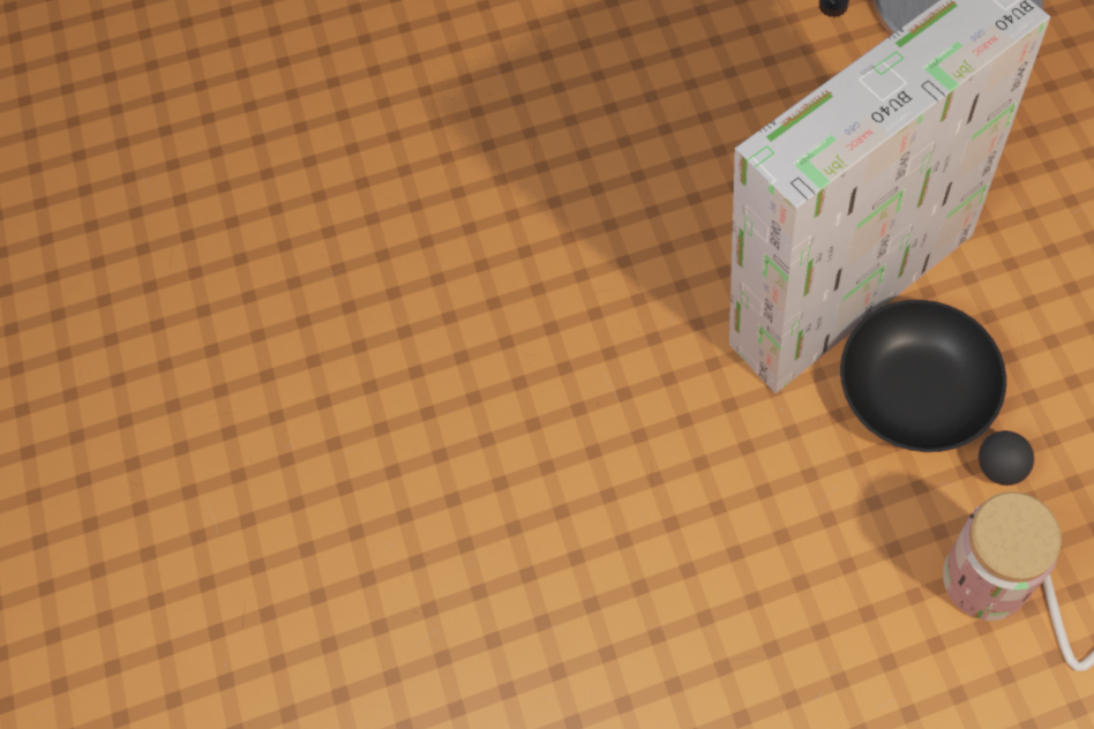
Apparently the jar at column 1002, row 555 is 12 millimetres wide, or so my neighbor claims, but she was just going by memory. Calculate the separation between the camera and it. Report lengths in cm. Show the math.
Actual size ≈ 5.9 cm
Opposite edges: (960, 532), (1043, 580)
Size in pixels = √((1043 - 960)² + (580 - 532)²) = 96 px
Focal length ≈ 1330 px
Distance = focal length · actual size / size in pixels = 1330 · 5.9 / 96 = 81.7 cm
